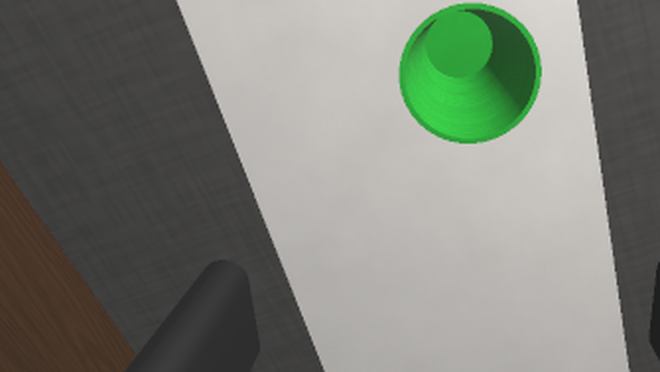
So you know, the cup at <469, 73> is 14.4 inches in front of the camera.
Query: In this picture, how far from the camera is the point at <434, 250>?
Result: approx. 17 inches
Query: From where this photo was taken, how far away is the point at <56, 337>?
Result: approx. 64.7 inches
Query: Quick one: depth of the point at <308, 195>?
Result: approx. 16.9 inches
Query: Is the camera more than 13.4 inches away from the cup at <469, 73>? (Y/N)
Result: Y
